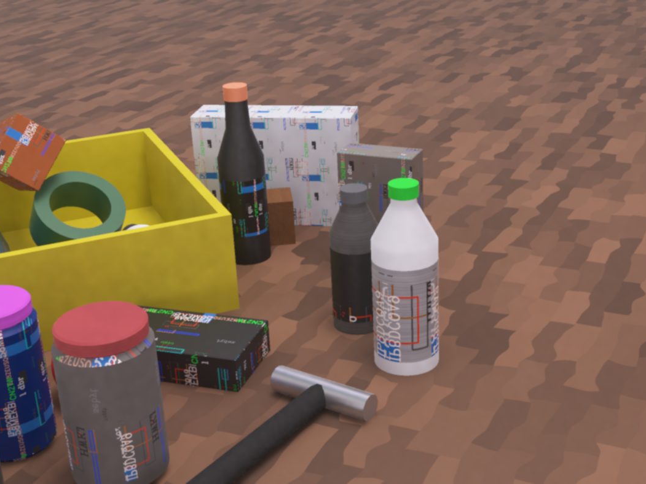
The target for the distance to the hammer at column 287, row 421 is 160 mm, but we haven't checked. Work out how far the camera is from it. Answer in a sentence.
It's 953 mm away.
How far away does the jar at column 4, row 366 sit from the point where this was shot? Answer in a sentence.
It's about 909 mm away.
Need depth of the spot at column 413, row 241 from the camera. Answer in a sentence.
I'd estimate 1010 mm.
